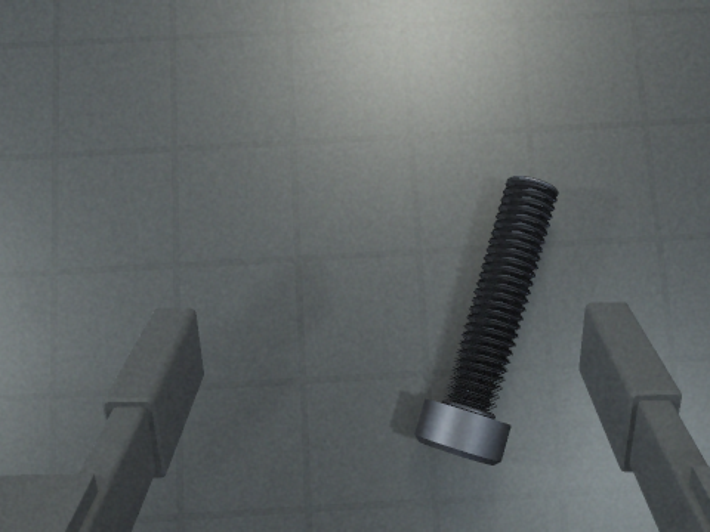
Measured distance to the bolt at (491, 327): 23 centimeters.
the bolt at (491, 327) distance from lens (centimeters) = 23
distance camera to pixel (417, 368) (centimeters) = 25
